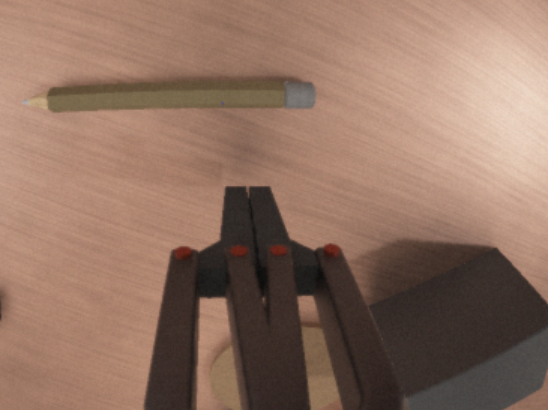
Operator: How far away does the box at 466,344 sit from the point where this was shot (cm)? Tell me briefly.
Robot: Close to 16 cm.
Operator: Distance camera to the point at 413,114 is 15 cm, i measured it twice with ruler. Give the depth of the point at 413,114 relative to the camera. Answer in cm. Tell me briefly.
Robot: That's 15 cm.
